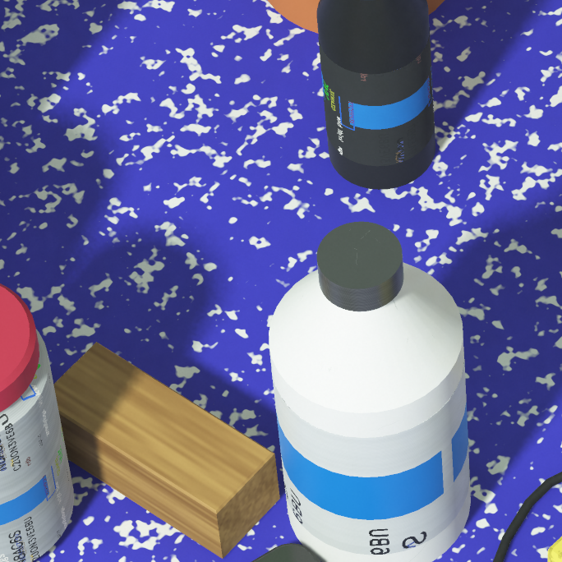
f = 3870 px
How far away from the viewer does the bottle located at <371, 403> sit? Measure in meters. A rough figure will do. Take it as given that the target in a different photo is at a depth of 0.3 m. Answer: 1.4 m
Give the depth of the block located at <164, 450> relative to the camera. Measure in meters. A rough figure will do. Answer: 1.4 m
